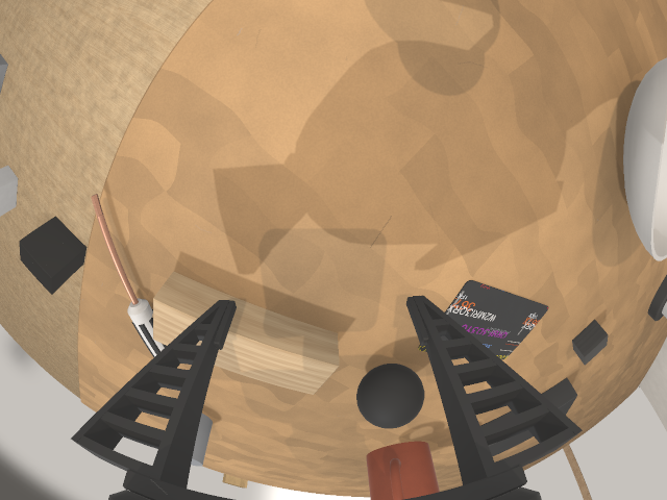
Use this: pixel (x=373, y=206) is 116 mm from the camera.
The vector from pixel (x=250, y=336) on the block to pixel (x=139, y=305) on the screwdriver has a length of 77 mm.
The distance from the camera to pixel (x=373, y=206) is 116 mm.
